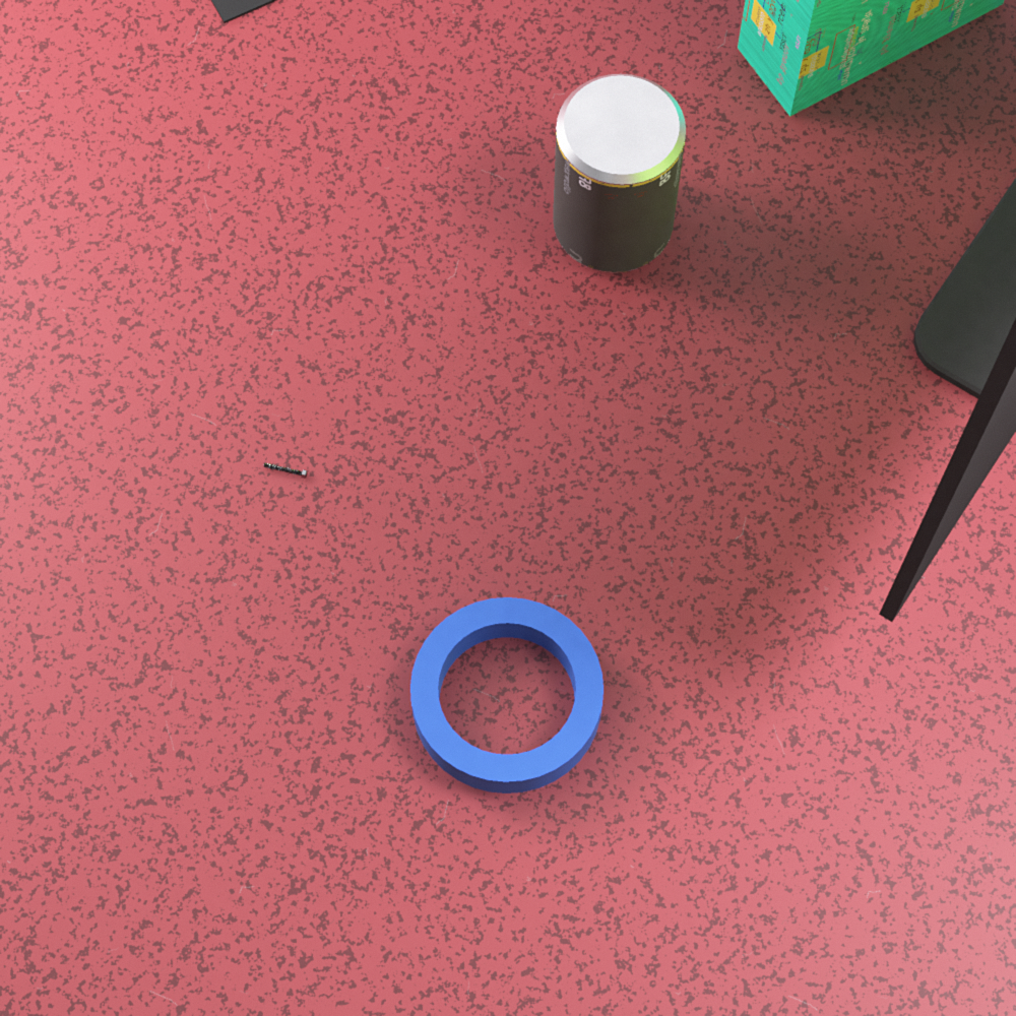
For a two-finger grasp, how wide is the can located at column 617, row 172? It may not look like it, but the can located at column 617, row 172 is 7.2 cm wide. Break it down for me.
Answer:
Real span = 7.2 cm, as given
So the width is 7.2 cm.
